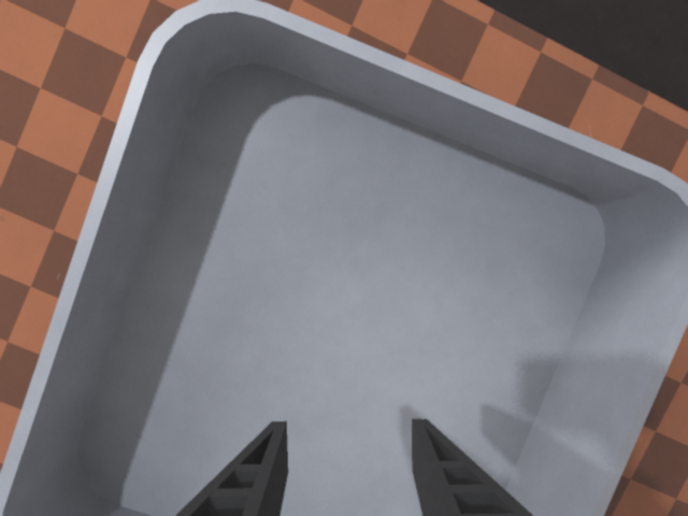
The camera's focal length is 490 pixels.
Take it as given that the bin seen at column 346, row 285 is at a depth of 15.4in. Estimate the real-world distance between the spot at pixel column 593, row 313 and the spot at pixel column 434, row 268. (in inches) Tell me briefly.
5.1in
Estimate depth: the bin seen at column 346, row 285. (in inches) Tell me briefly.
15.4in.
